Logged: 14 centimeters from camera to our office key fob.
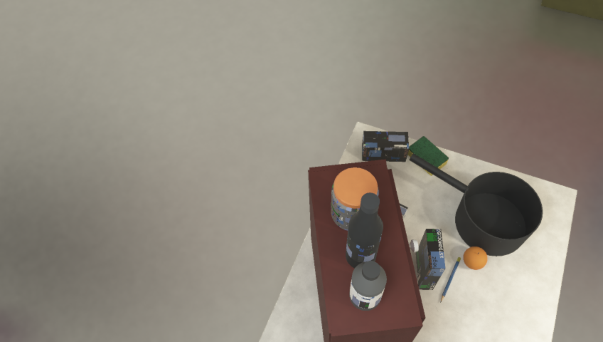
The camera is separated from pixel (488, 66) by 265.7 centimeters.
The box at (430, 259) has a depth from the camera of 121.2 centimeters.
